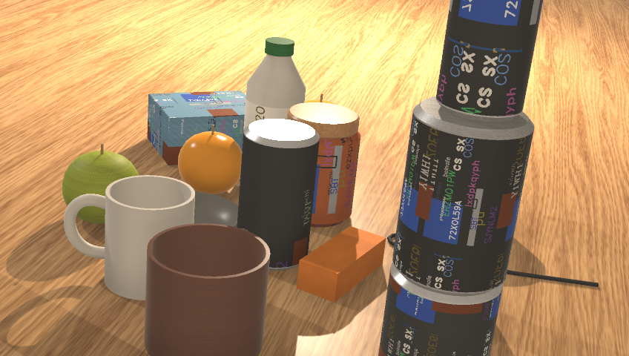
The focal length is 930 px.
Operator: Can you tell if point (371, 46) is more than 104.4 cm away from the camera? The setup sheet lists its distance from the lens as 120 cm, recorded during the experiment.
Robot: yes
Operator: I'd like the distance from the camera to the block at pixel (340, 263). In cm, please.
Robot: approximately 57.7 cm
